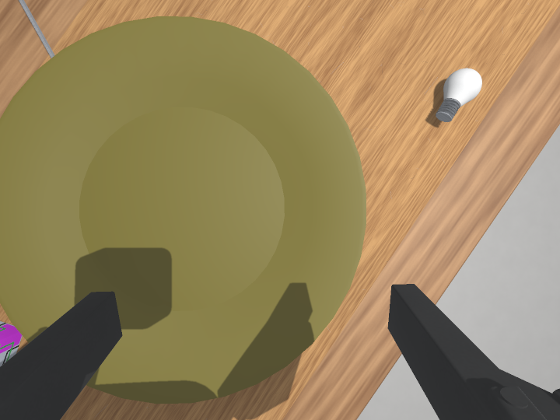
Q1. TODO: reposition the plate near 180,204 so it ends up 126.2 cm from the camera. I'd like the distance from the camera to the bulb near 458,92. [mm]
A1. 207 millimeters

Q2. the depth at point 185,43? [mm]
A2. 206 millimeters

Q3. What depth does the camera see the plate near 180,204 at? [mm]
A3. 217 millimeters

